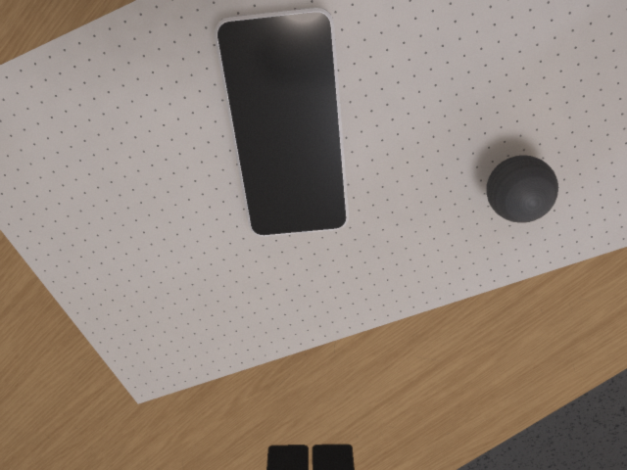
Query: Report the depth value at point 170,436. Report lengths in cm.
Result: 48.4
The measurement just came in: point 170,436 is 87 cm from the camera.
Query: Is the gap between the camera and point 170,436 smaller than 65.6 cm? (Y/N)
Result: N
